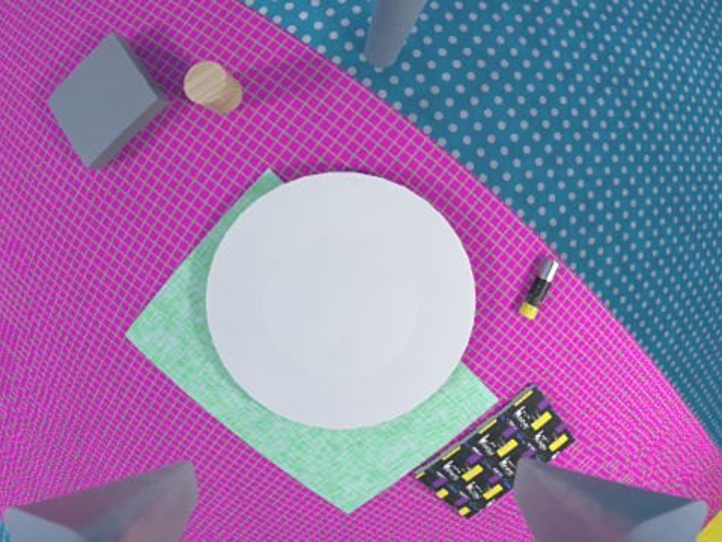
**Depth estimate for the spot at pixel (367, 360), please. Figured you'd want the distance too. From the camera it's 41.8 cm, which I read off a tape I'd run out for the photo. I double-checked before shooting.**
41.8 cm

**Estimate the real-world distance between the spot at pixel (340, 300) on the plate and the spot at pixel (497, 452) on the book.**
27.6 cm

